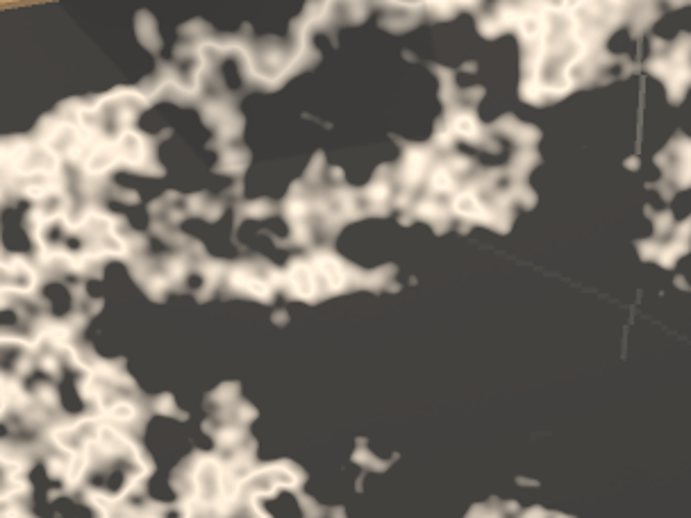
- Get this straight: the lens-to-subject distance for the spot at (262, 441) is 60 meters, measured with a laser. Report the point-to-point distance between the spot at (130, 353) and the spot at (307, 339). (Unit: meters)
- Looks like 0.024 meters.
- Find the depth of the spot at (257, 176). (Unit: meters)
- 0.184 meters.
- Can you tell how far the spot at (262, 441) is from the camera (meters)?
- Roughly 0.197 meters. The 60 meters figure must have the wrong number or unit.
